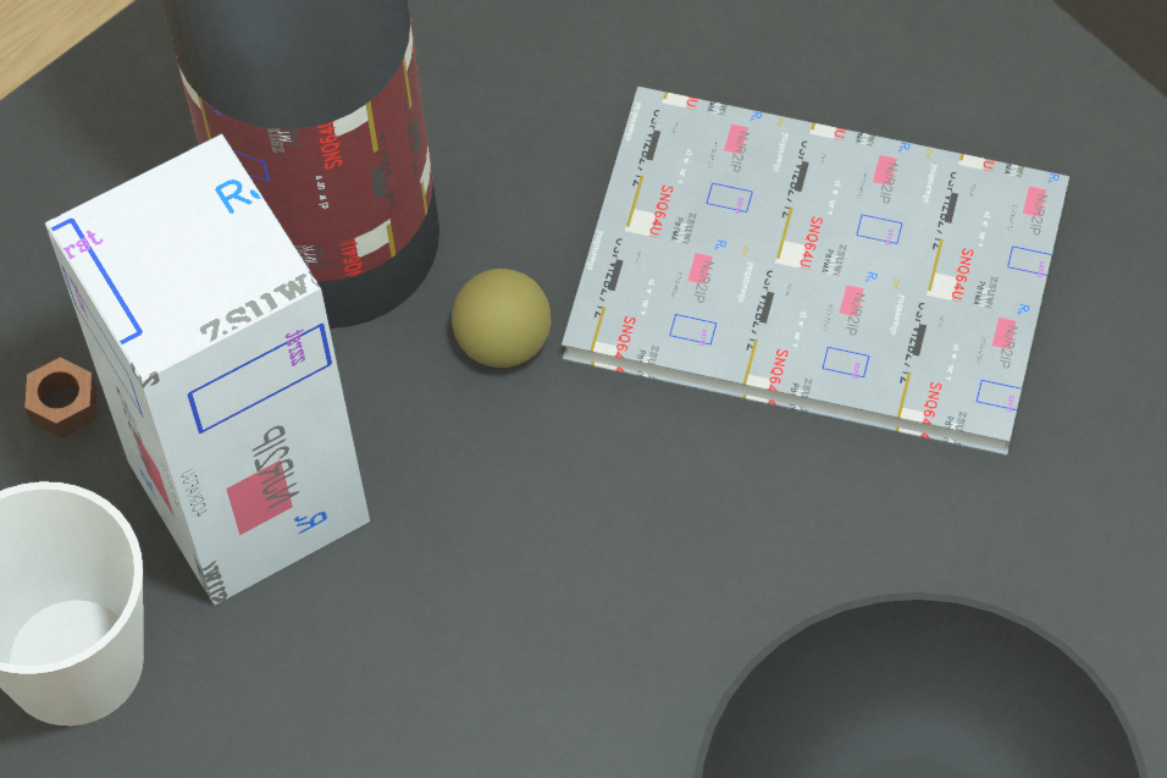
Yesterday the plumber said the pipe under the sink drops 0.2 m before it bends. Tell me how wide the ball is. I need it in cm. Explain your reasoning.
Distance from the camera: about 136.1 cm
Edges: (452, 318), (549, 318)
Size in pixels = 549 - 452 = 97 px
Focal length: about 3420 px
Real size = distance from the camera * size in pixels / focal length = 136.1 * 97 / 3420 = 3.9 cm
